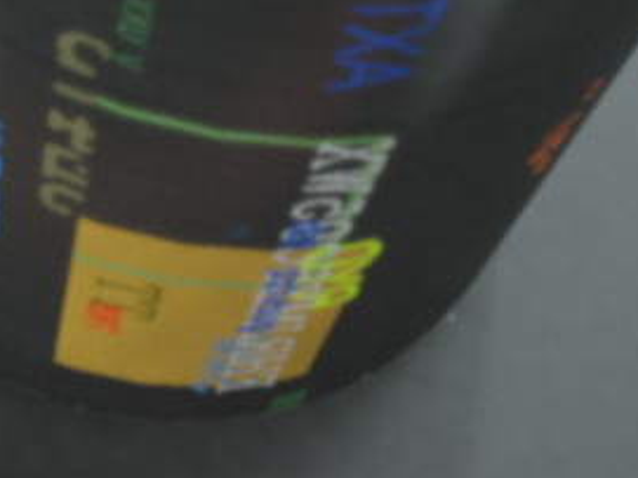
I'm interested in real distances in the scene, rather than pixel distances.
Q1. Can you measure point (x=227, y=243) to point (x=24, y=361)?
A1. 4 centimetres

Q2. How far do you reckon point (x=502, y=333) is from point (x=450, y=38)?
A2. 8.8 centimetres

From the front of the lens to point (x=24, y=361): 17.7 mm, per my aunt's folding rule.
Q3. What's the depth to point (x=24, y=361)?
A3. Roughly 17.7 centimetres. The 17.7 mm figure must have the wrong number or unit.

